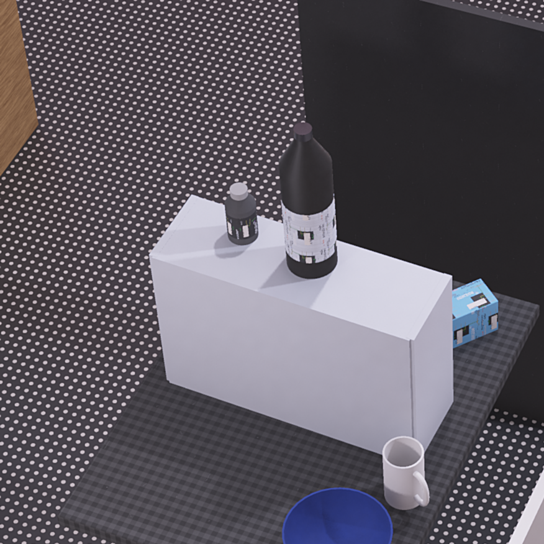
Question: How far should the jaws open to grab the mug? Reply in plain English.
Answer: The width of the mug is 7 centimeters.

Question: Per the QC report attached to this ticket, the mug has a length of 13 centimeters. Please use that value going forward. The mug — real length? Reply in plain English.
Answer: The true length of the mug, not its pixel size, is 13 centimeters.

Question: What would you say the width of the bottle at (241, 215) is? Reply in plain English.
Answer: The width of the bottle at (241, 215) is 5 centimeters.

